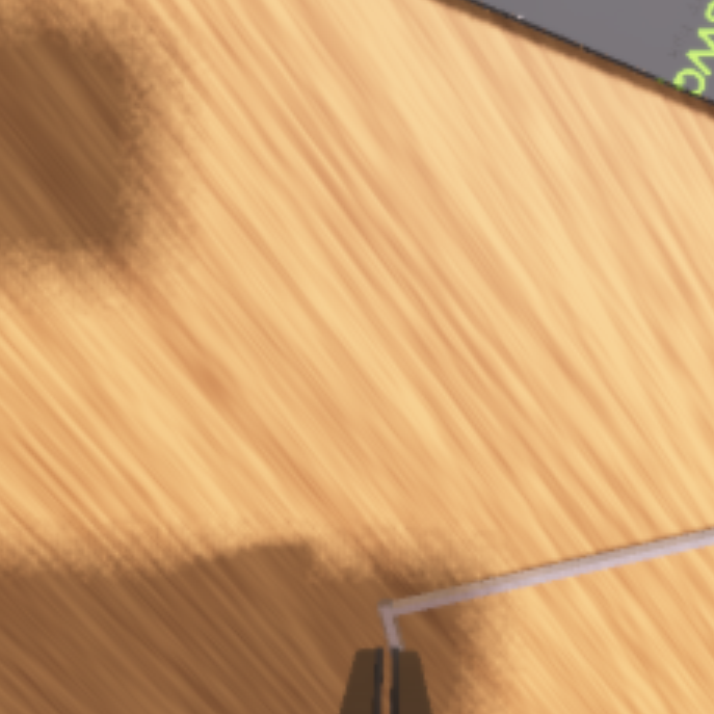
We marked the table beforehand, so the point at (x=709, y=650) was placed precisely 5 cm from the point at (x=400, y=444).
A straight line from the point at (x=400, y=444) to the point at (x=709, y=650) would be 5 cm long.
